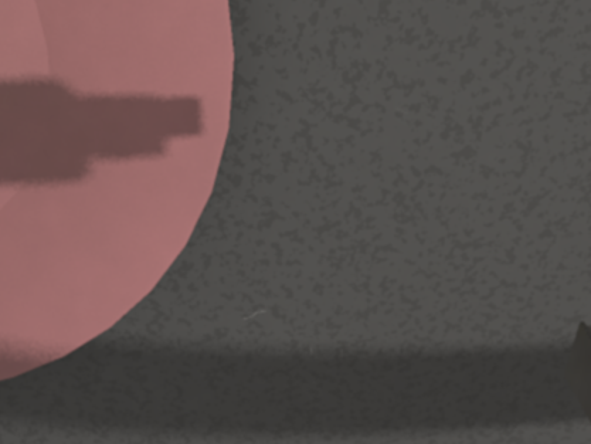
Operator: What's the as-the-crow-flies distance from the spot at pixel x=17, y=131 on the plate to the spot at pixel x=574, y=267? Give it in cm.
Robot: 20.8
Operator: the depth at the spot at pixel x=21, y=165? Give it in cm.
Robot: 22.9
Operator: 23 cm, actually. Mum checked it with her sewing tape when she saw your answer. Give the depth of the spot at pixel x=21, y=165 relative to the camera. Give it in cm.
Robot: 23
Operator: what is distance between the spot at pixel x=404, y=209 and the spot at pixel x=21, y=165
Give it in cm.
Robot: 13.3
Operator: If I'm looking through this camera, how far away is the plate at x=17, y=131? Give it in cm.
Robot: 22.3
